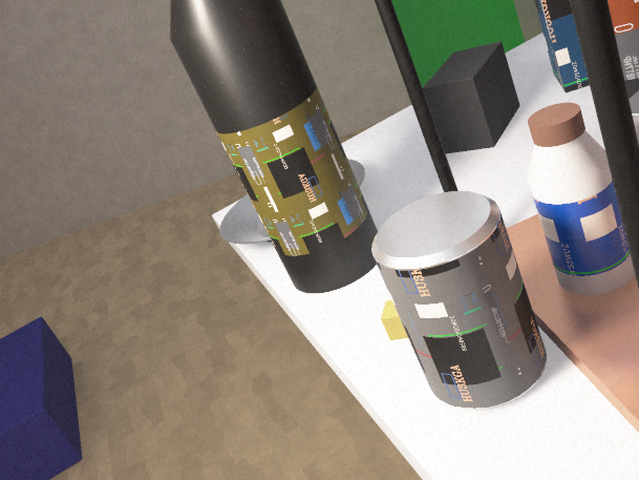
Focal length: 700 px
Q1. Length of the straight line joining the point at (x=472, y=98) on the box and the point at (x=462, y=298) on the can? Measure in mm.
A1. The distance is about 362 millimeters.

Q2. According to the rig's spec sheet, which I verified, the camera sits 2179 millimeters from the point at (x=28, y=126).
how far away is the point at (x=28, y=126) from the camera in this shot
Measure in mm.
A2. 2179 millimeters.

